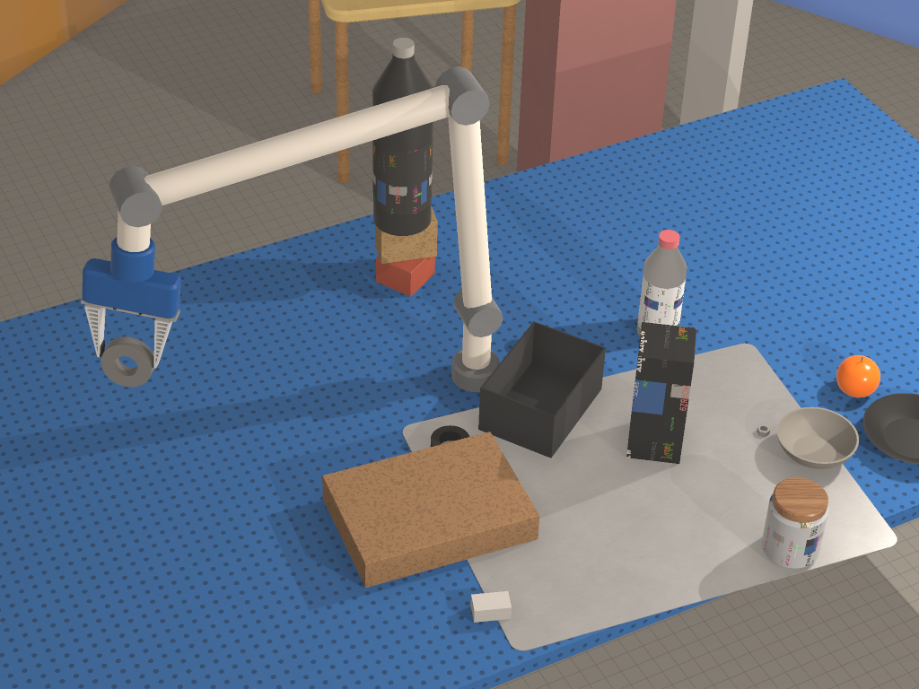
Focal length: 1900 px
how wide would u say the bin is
0.14 meters
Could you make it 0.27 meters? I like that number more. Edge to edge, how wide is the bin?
0.14 meters
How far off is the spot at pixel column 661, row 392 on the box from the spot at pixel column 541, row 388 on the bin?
0.25 meters
